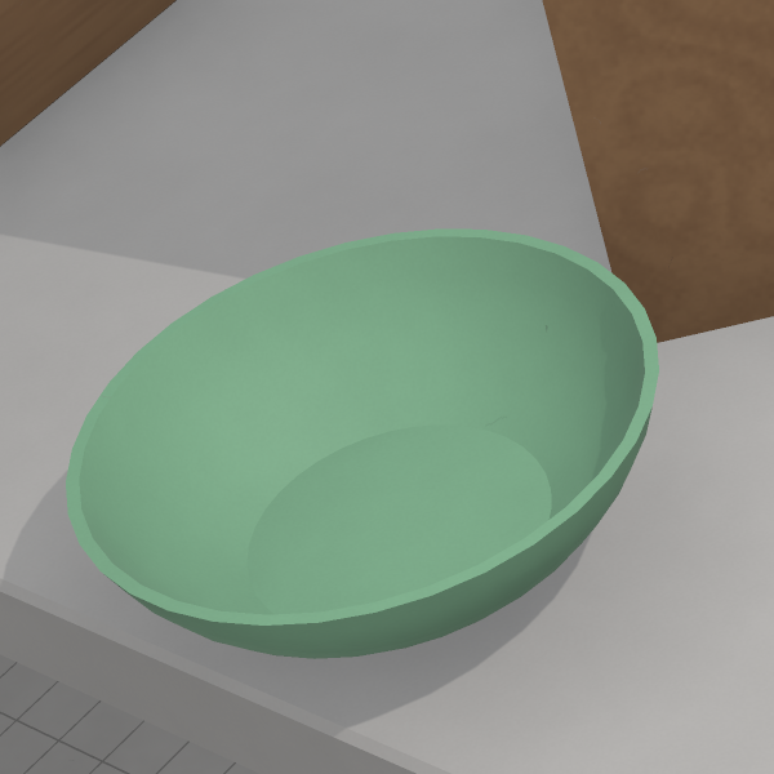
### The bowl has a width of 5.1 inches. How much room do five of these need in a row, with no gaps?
25.5 inches

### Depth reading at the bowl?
24.9 inches

